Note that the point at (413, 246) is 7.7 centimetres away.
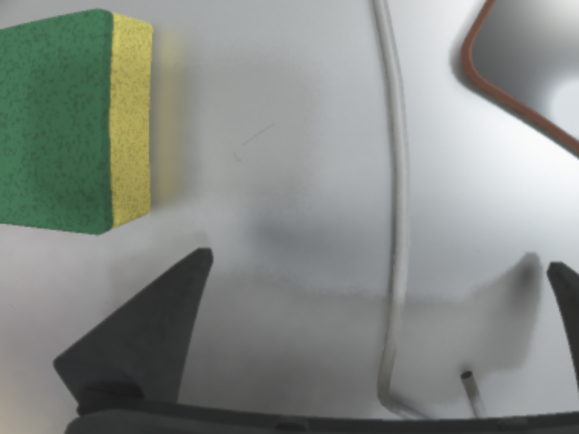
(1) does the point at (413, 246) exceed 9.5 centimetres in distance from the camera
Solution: no
